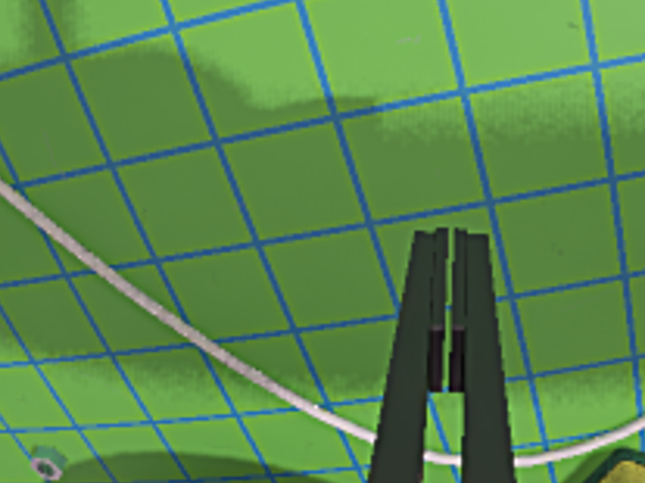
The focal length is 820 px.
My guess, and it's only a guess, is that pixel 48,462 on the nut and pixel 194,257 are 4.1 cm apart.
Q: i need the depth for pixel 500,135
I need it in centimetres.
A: Approximately 21 cm.
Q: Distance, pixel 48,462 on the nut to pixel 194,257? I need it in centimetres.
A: Approximately 12.9 cm.
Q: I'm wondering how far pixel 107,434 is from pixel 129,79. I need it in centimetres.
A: Approximately 15.1 cm.
